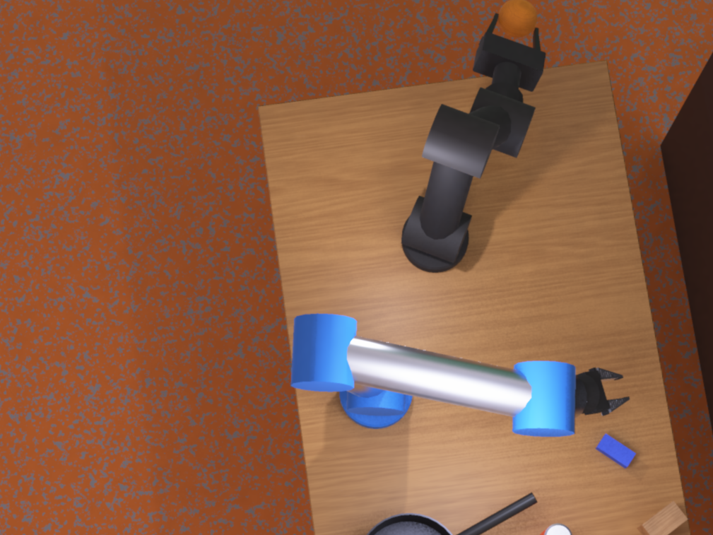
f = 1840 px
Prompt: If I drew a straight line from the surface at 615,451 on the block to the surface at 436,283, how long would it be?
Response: 0.48 m

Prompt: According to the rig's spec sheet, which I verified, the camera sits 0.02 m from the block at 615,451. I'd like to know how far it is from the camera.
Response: That 0.02 m doesn't fit this picture. I'd estimate 3.55 m.

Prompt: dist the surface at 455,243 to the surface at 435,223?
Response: 0.07 m

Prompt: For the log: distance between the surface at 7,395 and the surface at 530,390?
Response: 1.61 m

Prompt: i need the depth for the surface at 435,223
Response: 3.48 m

